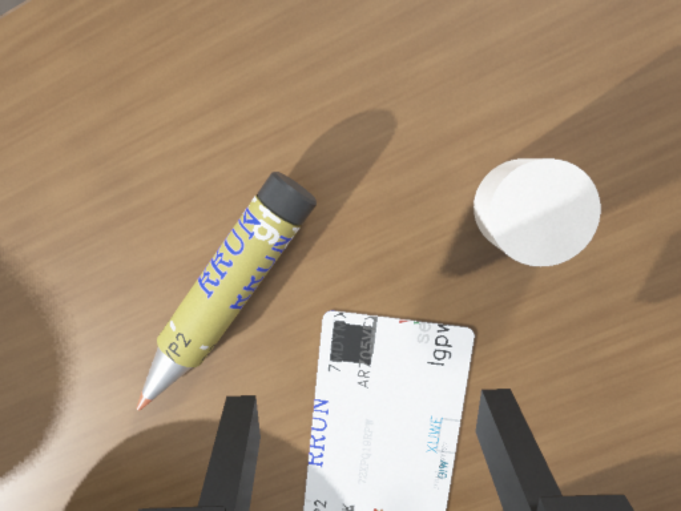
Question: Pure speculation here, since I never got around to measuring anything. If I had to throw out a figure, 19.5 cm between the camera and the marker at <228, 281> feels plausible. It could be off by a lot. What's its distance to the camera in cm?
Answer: 16.3

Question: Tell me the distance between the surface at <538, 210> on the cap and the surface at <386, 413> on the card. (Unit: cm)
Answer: 9.2

